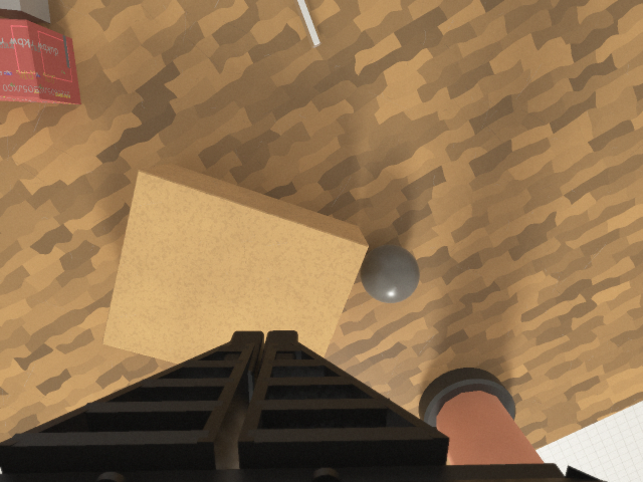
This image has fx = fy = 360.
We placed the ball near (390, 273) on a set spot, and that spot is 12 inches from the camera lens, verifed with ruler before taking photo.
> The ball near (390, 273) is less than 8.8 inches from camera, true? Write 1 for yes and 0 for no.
0
